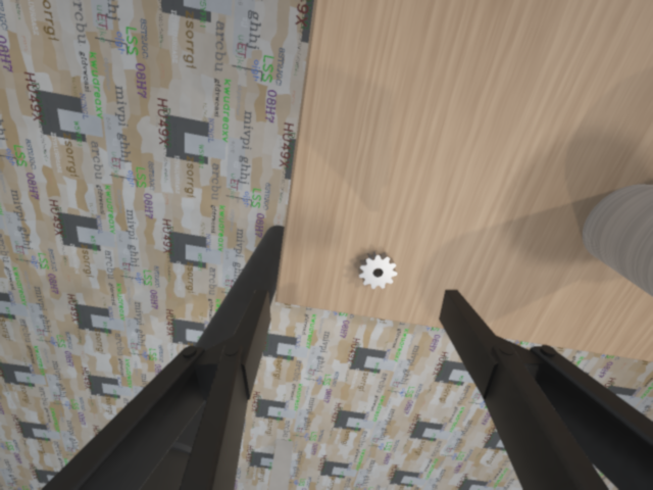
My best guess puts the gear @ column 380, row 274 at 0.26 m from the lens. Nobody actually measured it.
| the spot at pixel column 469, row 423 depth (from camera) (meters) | 1.22 |
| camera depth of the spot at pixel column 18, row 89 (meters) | 0.76 |
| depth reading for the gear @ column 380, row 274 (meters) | 0.22 |
